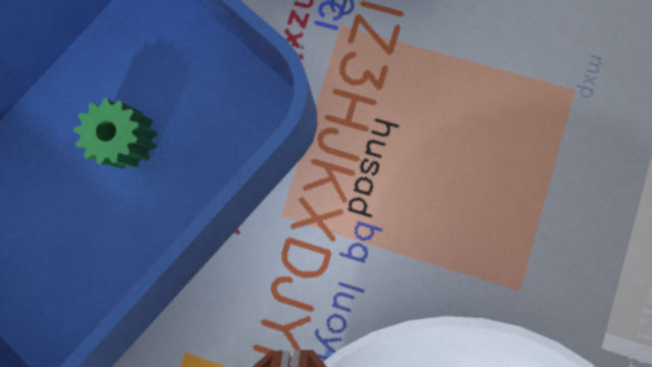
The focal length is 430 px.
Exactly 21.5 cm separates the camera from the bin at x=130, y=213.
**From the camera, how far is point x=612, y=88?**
In camera coordinates, point x=612, y=88 has a depth of 21 cm.

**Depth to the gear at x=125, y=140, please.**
The z-distance from the camera to the gear at x=125, y=140 is 19.7 cm.

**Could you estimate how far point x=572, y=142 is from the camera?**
Relative to the camera, point x=572, y=142 sits at a depth of 20.9 cm.

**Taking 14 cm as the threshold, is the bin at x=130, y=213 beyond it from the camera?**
Yes

